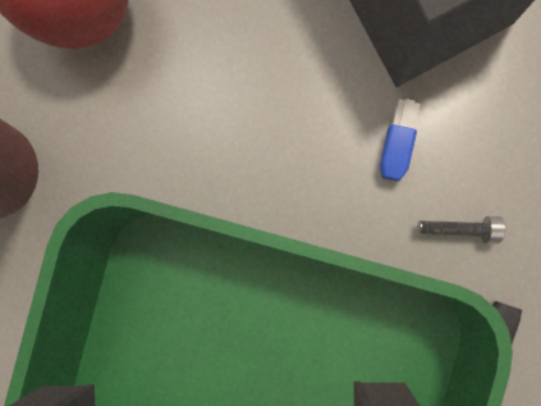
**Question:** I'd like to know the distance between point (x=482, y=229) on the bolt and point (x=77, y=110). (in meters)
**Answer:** 0.238

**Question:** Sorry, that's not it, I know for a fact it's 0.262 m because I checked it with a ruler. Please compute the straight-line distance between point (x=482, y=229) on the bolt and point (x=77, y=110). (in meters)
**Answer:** 0.262

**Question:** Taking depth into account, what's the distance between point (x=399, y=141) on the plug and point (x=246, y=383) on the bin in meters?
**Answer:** 0.175

